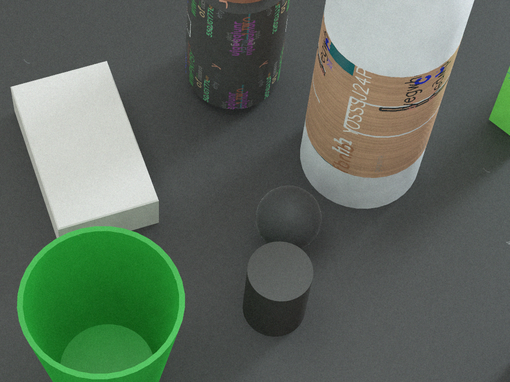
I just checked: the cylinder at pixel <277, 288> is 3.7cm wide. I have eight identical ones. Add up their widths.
29.6cm
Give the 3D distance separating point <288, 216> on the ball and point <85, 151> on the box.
13.3cm
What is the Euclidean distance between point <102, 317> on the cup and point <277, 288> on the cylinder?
10.9cm
